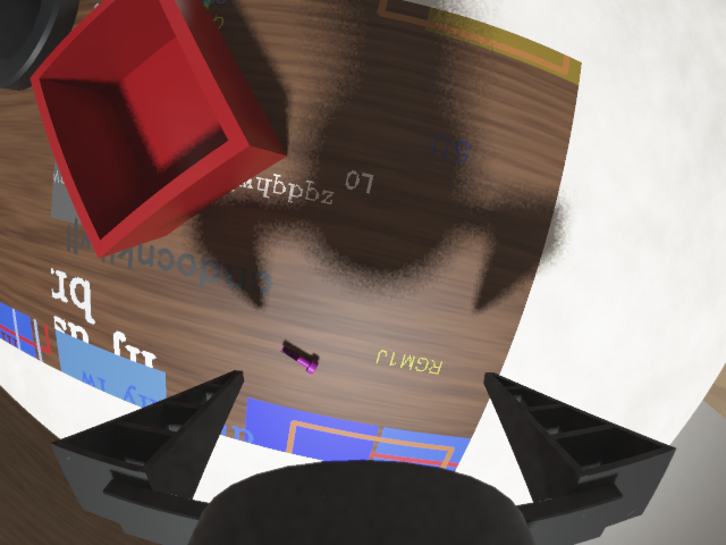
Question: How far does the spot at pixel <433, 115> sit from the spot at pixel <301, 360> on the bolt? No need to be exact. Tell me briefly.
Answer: About 5 inches.

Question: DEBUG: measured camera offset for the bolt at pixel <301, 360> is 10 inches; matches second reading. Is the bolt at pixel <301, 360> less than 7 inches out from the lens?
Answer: no

